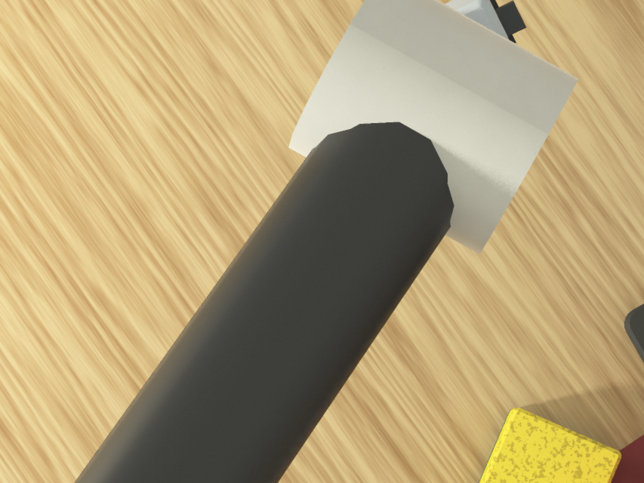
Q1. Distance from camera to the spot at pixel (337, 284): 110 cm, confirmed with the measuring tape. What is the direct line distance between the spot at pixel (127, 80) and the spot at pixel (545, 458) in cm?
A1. 38.1

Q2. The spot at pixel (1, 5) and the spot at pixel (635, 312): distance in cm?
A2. 47.7

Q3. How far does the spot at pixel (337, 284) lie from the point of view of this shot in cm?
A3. 110

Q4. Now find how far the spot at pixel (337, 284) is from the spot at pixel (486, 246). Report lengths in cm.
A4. 57.5

